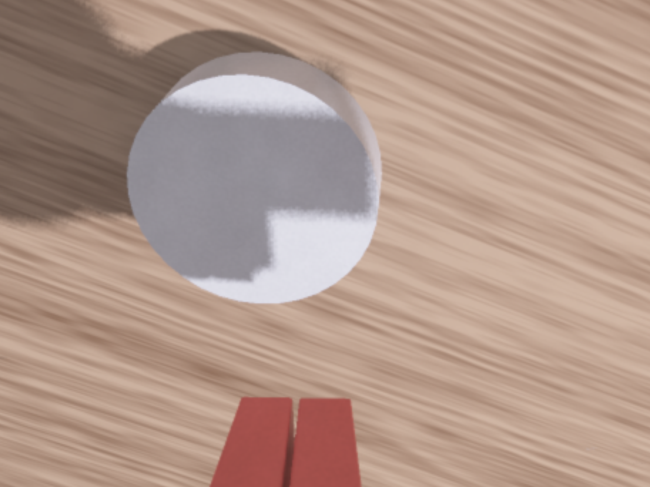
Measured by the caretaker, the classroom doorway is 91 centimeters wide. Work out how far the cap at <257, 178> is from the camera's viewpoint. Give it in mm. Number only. 153
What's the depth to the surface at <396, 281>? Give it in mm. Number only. 180
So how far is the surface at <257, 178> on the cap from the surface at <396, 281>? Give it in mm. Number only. 47
